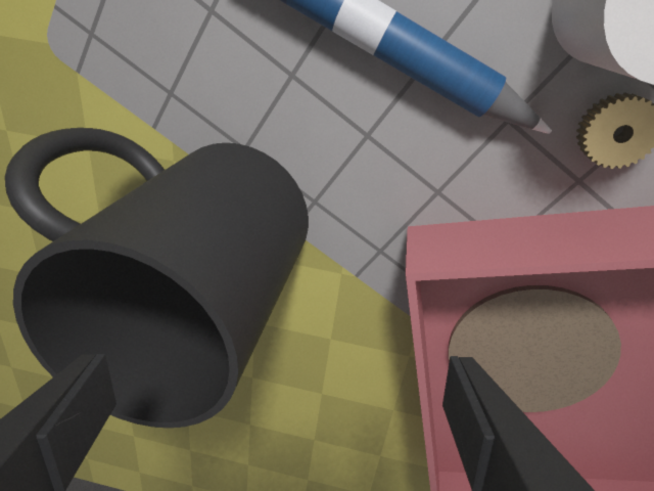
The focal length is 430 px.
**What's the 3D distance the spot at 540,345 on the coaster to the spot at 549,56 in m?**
0.146 meters.

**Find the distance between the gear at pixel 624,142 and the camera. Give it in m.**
0.179 meters.

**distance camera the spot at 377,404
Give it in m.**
0.291 meters.

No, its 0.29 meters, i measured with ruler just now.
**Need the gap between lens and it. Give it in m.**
0.29 meters.

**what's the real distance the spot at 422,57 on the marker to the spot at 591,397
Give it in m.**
0.215 meters.

